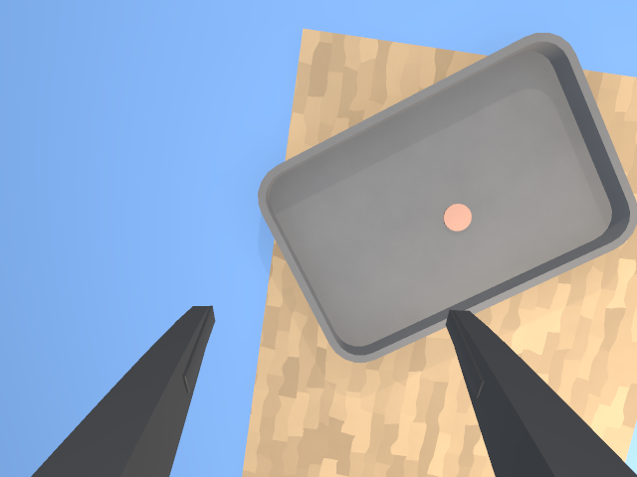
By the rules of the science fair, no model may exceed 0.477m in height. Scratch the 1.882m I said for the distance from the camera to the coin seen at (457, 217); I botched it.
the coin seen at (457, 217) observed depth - 0.274m
